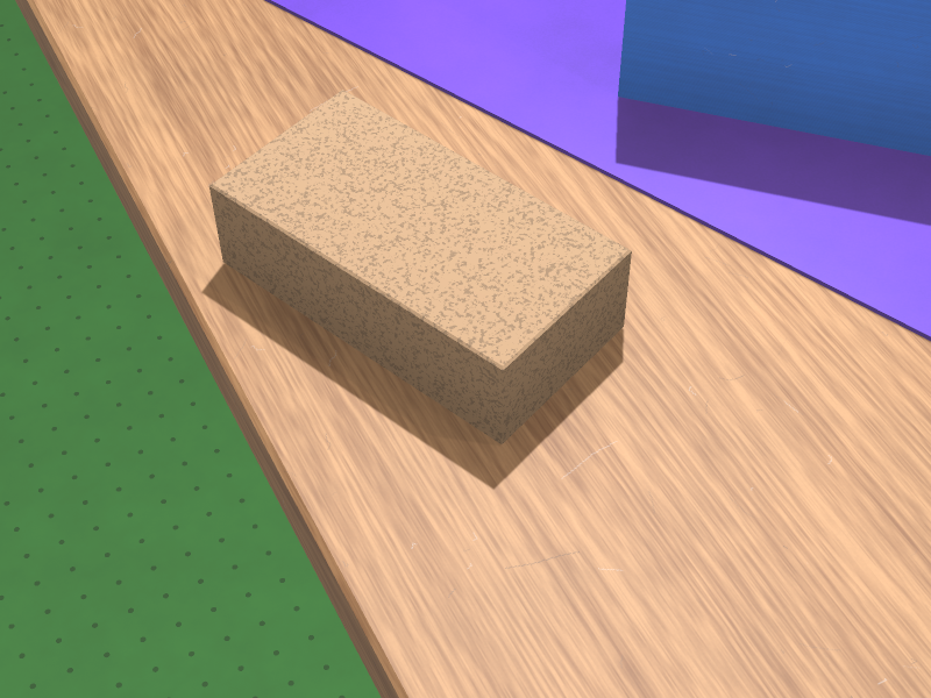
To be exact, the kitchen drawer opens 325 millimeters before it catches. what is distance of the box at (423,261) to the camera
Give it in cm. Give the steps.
True size ≈ 13.0 cm
Endpoints: (262, 148), (587, 361)
Apparent size = sqrt((587 - 262)^2 + (361 - 148)^2) = 389 px
Focal length ≈ 1510 px
Depth = focal length * true size / apparent size = 1510 * 13.0 / 389 = 50.5 cm
